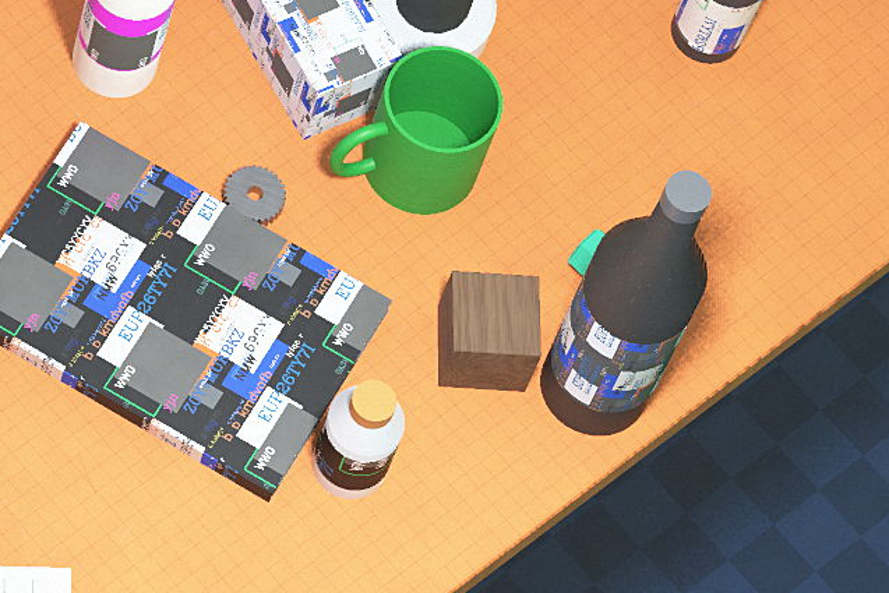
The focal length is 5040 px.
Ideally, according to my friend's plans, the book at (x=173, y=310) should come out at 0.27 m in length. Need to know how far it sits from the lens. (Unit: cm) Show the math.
True size ≈ 25.0 cm
Edge pixels: (15, 217), (330, 401)
Size in pixels = sqrt((330 - 15)^2 + (401 - 217)^2) = 365 px
Depth = focal length * true size / size in pixels = 5040 * 25.0 / 365 = 345.2 cm
